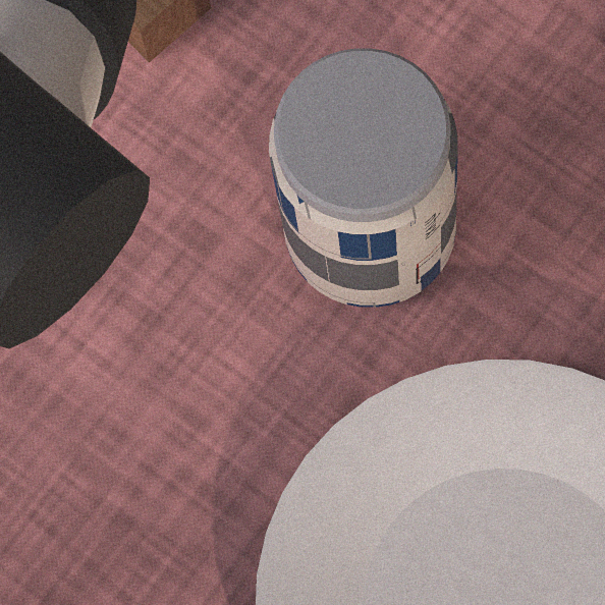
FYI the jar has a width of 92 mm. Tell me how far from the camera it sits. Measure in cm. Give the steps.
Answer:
Actual span = 9.2 cm (given)
Opposite edges: (273, 177), (456, 177)
Span in the image = 456 - 273 = 183 px
Focal length ≈ 2530 px
Depth = focal length · actual span / span in the image = 2530 · 9.2 / 183 = 127.2 cm
